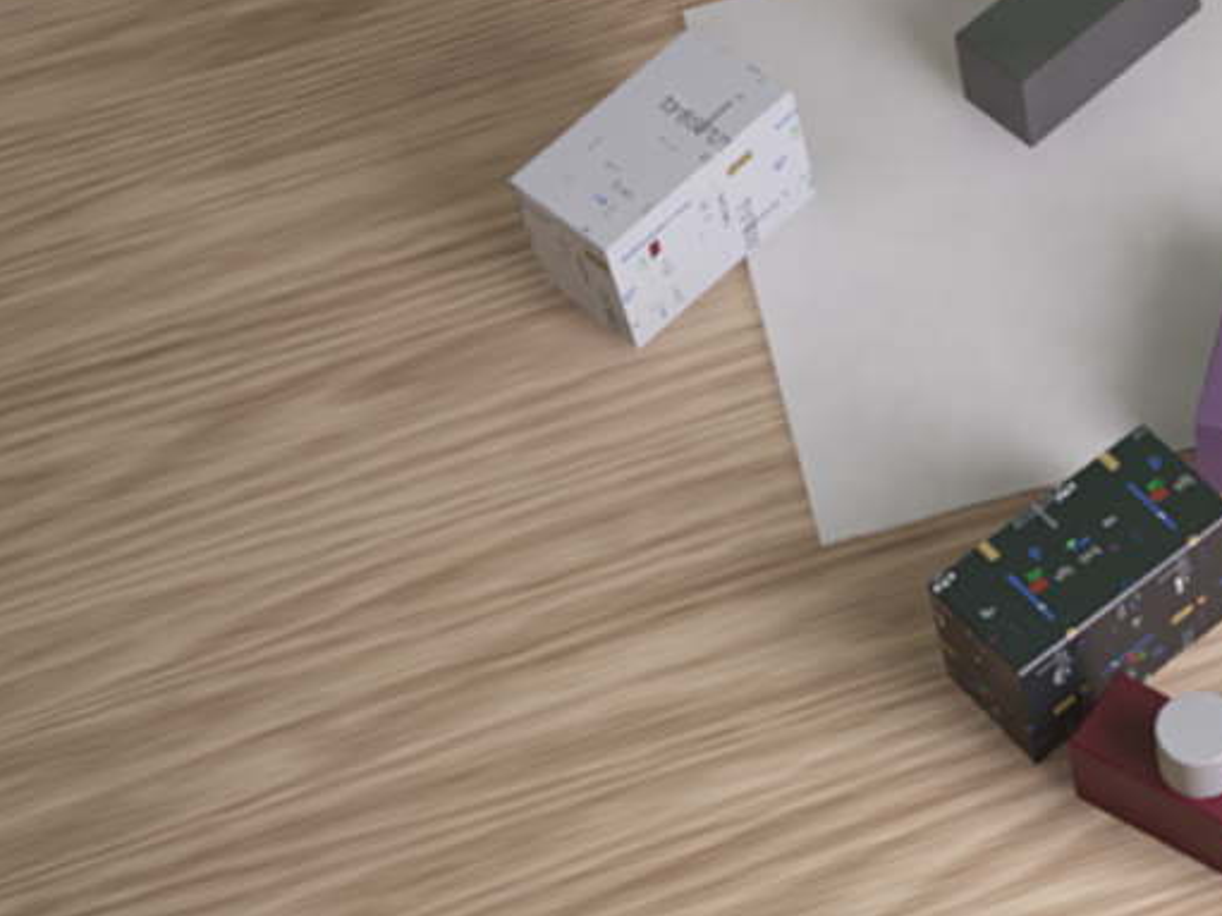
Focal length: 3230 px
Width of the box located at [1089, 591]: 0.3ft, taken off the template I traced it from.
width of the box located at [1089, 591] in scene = 0.3ft
